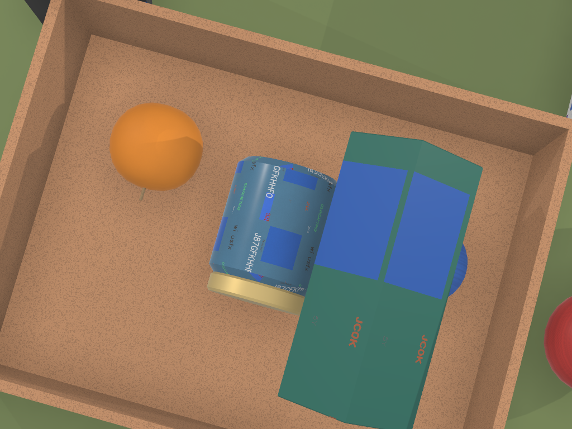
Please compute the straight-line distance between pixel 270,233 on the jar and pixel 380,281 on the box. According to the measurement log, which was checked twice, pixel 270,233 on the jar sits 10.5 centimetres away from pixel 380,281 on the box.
10.5 centimetres
